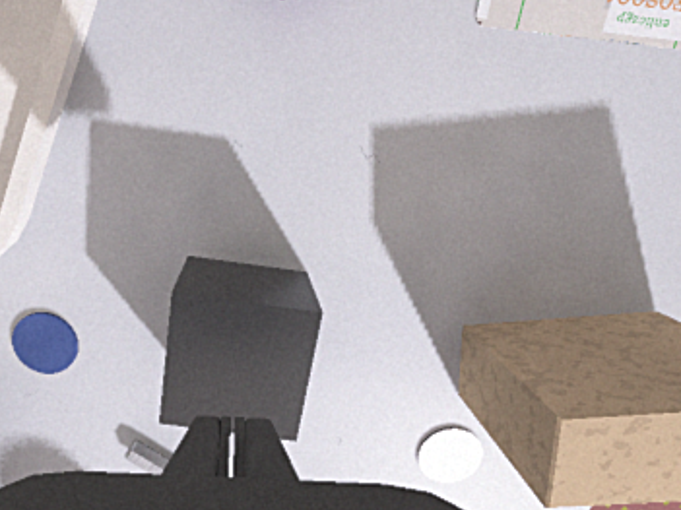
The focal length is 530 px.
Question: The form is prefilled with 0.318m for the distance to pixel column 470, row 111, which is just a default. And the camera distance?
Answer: About 0.187m.

